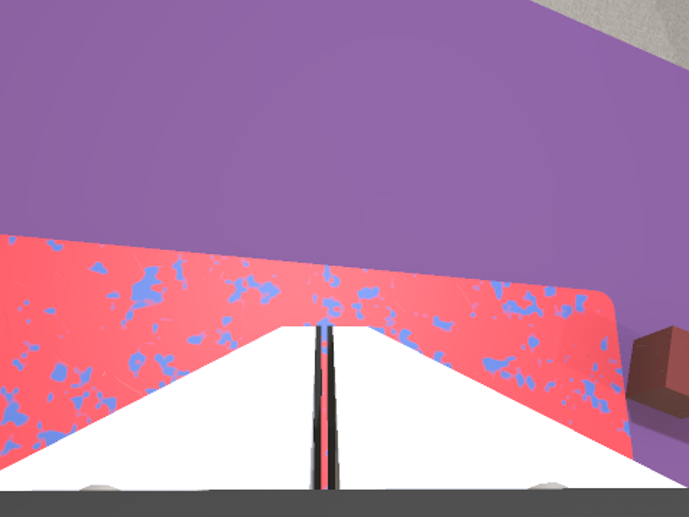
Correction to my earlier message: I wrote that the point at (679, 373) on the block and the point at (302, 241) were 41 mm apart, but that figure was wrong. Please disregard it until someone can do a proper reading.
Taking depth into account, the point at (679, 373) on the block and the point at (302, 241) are 197 mm apart.
